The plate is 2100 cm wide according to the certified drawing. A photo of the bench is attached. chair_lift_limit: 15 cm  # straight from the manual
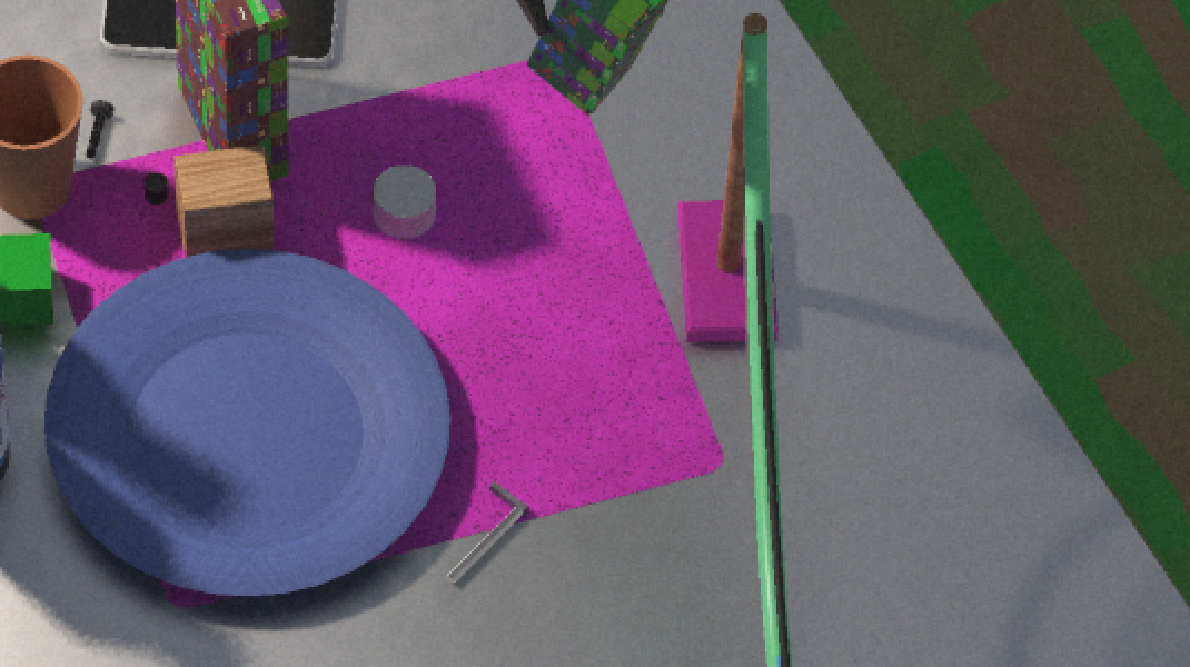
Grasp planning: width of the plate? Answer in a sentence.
About 23 cm, going by the photo. Is 2100 cm a typo?
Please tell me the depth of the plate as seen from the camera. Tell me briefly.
Depth: 350 cm.
